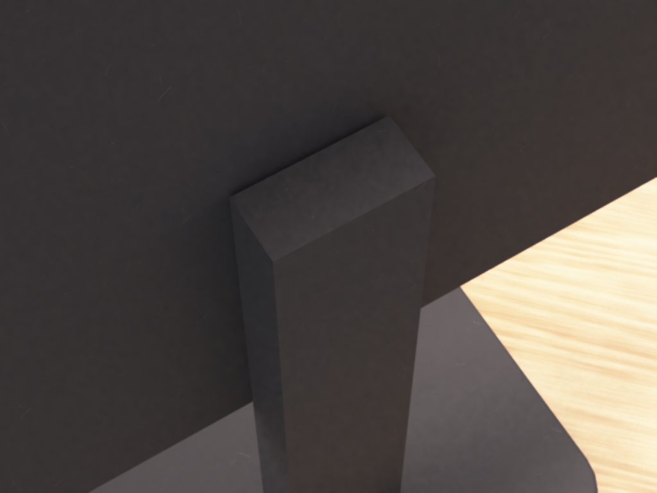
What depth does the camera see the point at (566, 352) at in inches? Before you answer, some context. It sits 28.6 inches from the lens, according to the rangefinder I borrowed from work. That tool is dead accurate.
28.6 inches.
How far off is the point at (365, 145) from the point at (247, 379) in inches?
5.4 inches.
